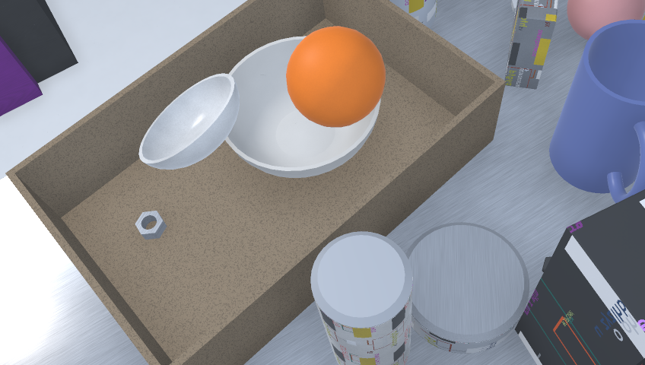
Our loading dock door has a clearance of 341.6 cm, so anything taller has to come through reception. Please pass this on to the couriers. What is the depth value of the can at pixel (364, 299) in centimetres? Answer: 32.7 cm.
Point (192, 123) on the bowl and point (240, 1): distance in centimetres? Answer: 153.7 cm.
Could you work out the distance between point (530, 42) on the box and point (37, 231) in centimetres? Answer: 41.5 cm.
